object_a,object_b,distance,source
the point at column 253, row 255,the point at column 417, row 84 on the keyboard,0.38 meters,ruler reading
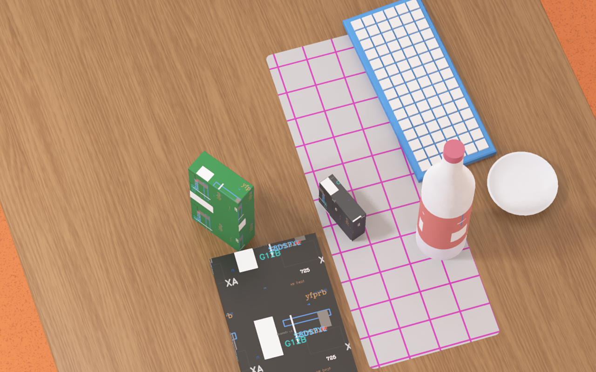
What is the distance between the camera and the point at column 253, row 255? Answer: The camera is 3.49 meters from the point at column 253, row 255.
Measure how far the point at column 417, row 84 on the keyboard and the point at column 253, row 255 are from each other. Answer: It comes to 0.38 meters.
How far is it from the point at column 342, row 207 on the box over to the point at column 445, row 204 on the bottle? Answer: 0.19 meters
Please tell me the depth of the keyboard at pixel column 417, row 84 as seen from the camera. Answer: 3.62 meters from the camera.
